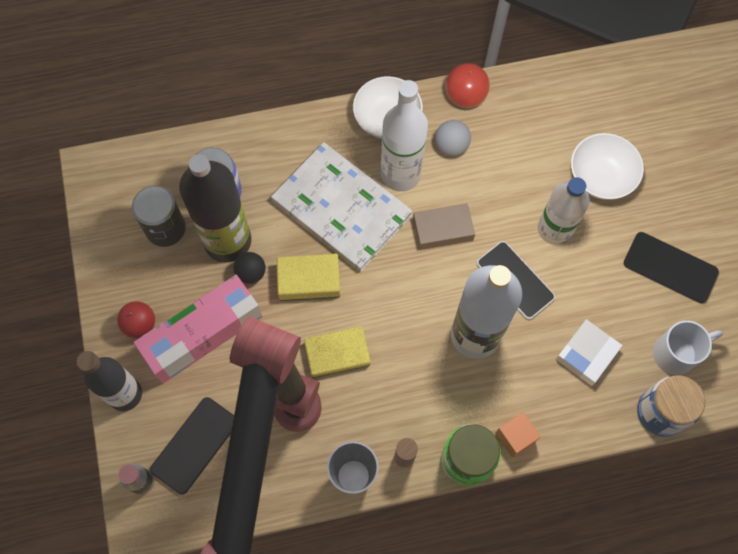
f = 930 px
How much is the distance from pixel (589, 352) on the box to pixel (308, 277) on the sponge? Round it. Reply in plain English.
The distance from pixel (589, 352) on the box to pixel (308, 277) on the sponge is 0.5 metres.
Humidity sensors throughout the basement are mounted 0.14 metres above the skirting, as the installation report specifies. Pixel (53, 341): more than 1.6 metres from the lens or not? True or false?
True.
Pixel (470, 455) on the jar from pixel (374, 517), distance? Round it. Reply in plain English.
The straight-line distance between pixel (470, 455) on the jar and pixel (374, 517) is 0.8 metres.
